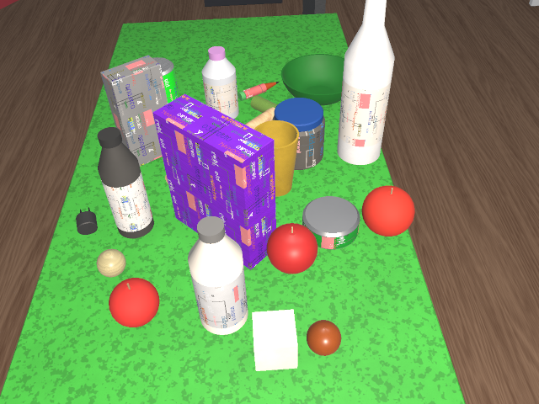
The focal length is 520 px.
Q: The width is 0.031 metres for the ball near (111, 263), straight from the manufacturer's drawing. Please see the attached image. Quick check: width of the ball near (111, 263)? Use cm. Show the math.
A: Real size = 3.1 cm (as stated)
There's nothing to calculate: the width is 3.1 cm.
